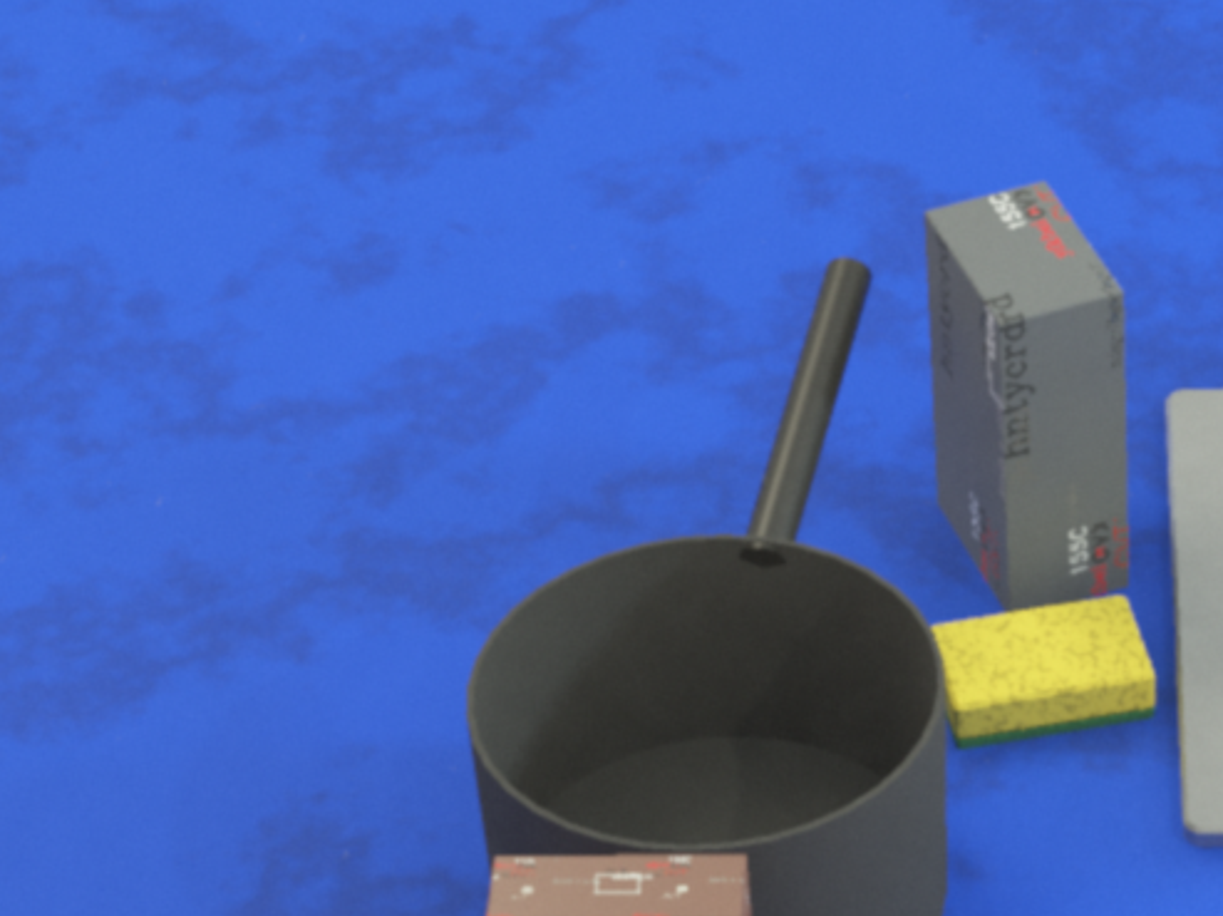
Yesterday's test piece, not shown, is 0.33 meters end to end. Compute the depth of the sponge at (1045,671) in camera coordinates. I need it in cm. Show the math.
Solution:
Physical span ≈ 9.1 cm
Opposite edges: (946, 687), (1147, 655)
Apparent span = sqrt((1147 - 946)^2 + (687 - 655)^2) = 204 px
Focal length ≈ 5390 px
Distance = focal length * physical span / apparent span = 5390 * 9.1 / 204 = 240.4 cm
